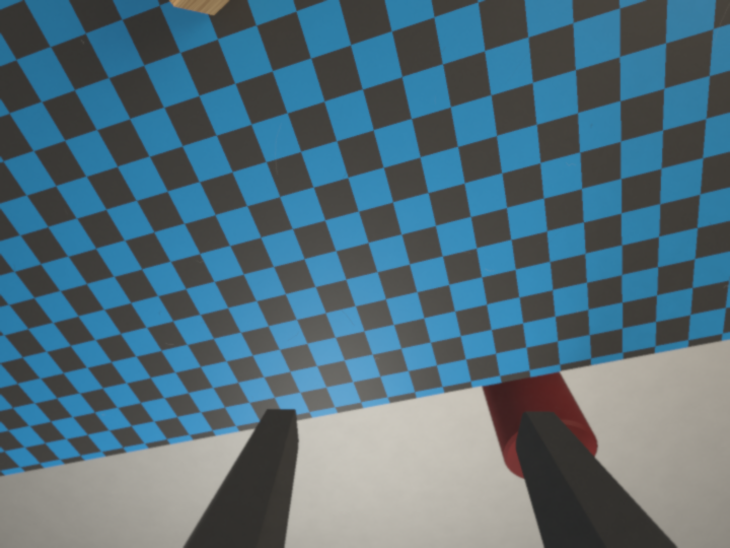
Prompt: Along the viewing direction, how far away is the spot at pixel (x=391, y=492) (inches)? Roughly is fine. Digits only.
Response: 62

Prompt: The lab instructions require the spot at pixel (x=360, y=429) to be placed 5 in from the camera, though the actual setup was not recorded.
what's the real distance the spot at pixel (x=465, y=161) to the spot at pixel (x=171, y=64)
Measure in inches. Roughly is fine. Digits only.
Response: 8

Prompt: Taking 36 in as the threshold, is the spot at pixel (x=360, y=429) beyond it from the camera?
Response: Yes

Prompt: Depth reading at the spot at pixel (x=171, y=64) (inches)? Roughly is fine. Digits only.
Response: 11

